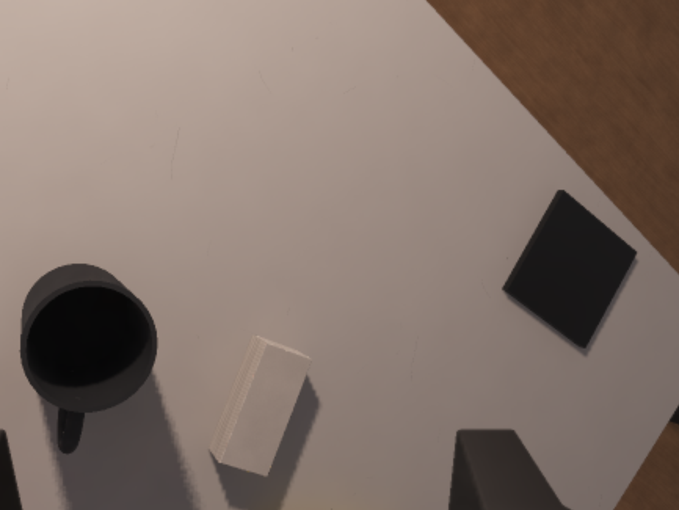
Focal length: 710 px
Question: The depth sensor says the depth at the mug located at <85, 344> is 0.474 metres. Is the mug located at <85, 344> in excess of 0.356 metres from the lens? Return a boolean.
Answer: True

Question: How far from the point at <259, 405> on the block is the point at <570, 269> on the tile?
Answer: 0.302 metres.

